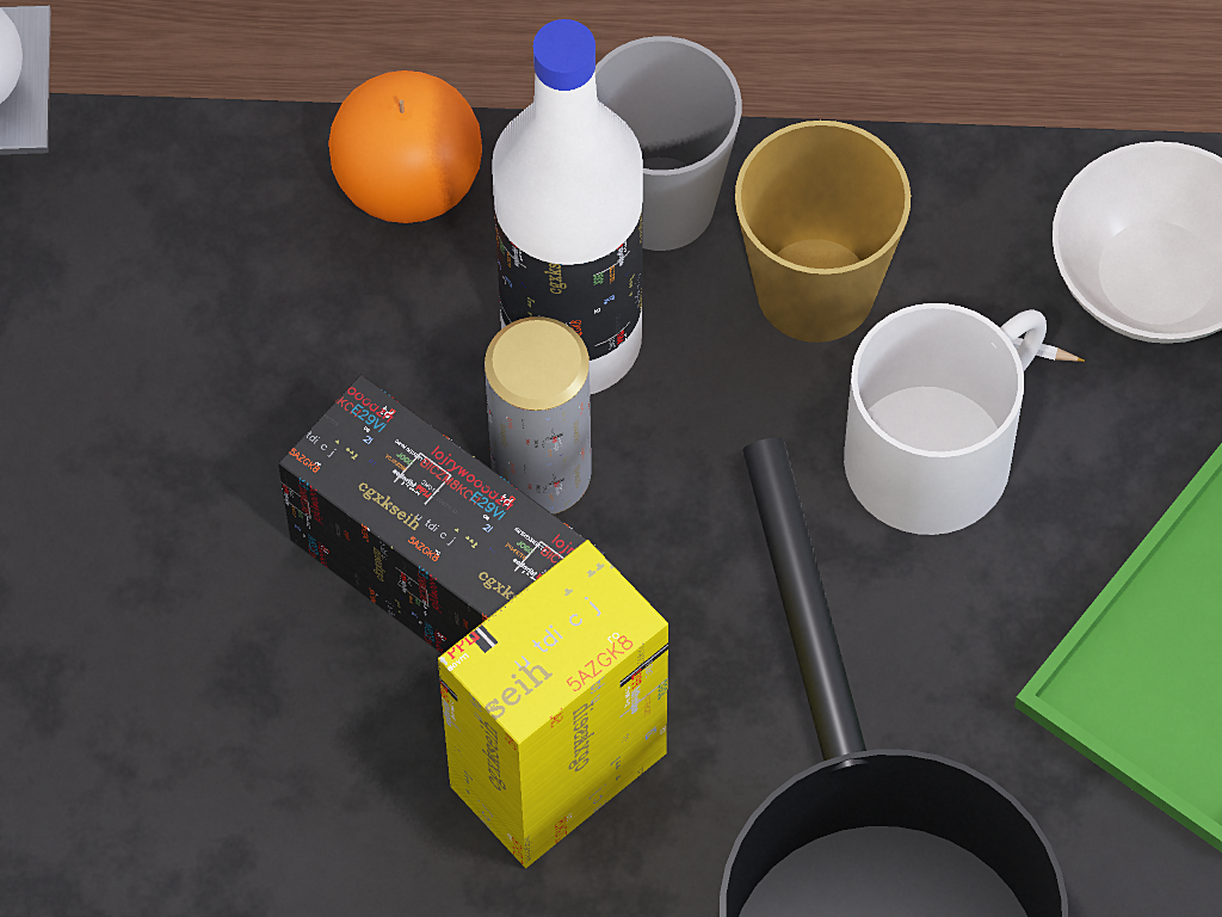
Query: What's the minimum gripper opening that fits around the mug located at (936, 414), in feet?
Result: 0.3 ft
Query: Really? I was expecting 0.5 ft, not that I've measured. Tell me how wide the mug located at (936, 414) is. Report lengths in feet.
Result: 0.3 ft
